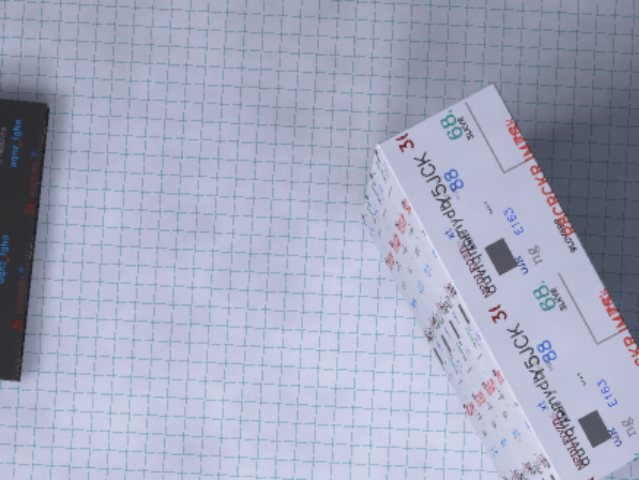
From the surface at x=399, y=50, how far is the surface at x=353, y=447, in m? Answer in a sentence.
Between the surface at x=399, y=50 and the surface at x=353, y=447, the distance is 0.21 m.

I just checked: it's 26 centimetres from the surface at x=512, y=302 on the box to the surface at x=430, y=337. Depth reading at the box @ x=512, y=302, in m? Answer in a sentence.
The box @ x=512, y=302 has a depth from the camera of 1.53 m.

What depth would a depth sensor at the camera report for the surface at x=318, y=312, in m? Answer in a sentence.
Measured from the camera, the surface at x=318, y=312 is 1.83 m away.

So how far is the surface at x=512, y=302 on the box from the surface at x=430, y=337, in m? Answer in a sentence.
As the crow flies, the surface at x=512, y=302 on the box to the surface at x=430, y=337 is 0.26 m.

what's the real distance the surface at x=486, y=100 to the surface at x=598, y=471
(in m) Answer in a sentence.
The straight-line distance between the surface at x=486, y=100 and the surface at x=598, y=471 is 0.17 m.

